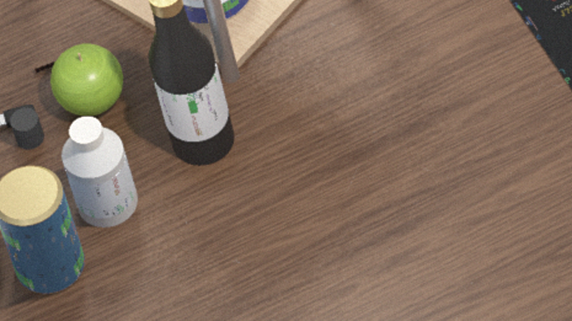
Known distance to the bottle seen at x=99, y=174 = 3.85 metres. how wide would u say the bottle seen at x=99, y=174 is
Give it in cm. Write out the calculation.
Depth: about 385.0 cm (from the question)
Edge pixels: (69, 180), (127, 162)
Size in the image = sqrt((127 - 69)^2 + (180 - 162)^2) = 61 px
Focal length: about 4160 px
Real size = depth * size in the image / focal length = 385.0 * 61 / 4160 = 5.6 cm
